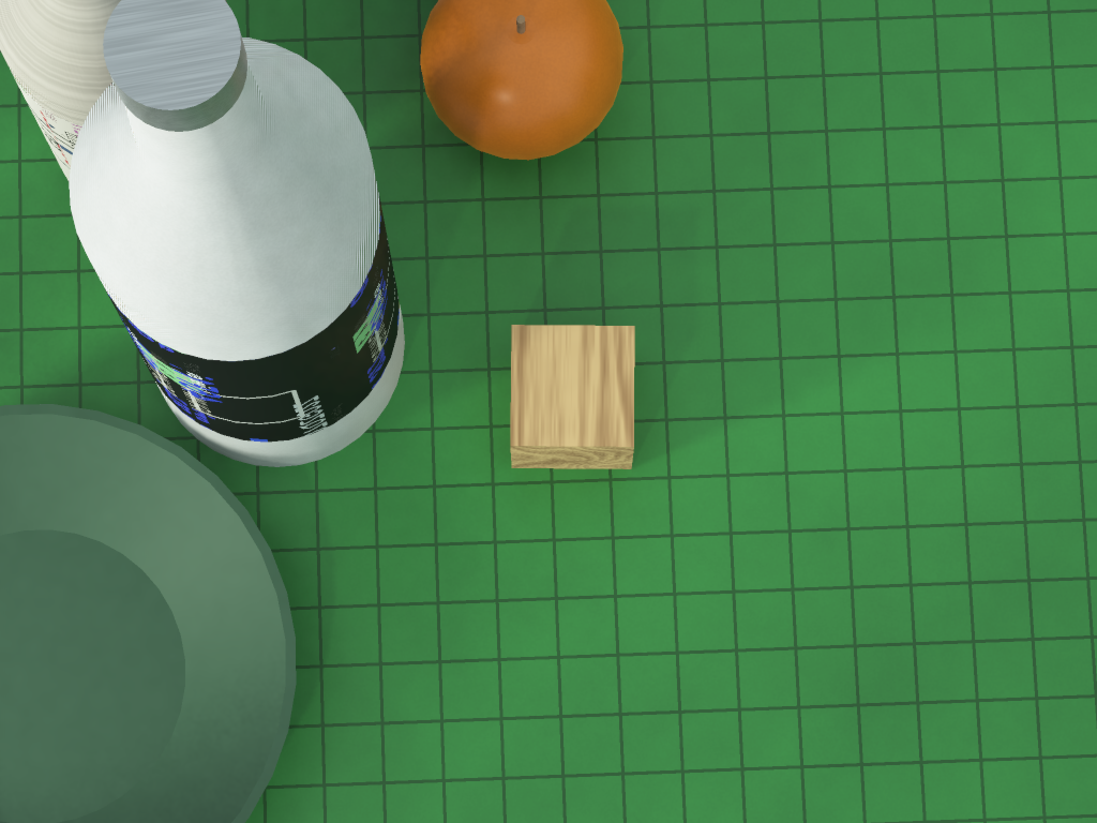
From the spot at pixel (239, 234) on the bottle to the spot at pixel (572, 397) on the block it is 20.1 centimeters.
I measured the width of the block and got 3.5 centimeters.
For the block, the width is 3.5 centimeters.
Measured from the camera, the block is 100.9 centimeters away.
